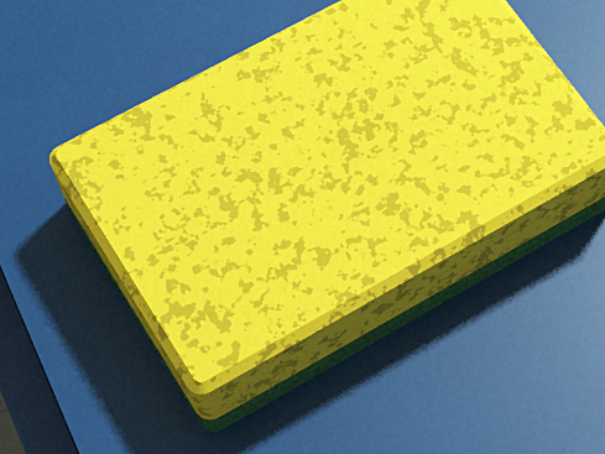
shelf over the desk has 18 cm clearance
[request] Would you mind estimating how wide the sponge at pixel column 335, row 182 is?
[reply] ~7.7 cm
